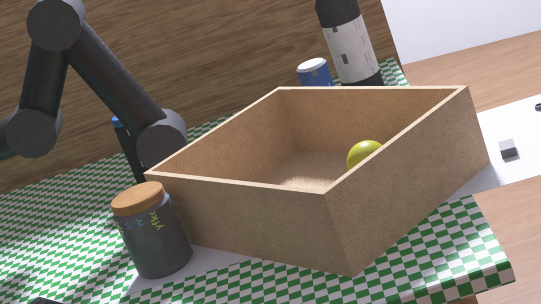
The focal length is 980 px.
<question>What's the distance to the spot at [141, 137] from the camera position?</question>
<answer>The z-distance from the camera to the spot at [141, 137] is 1.6 m.</answer>
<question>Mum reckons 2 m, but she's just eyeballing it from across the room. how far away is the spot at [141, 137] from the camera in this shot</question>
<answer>The depth of the spot at [141, 137] is 1.6 m.</answer>
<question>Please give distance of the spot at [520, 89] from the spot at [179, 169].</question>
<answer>The segment joining the spot at [520, 89] and the spot at [179, 169] has a length of 2.01 m.</answer>
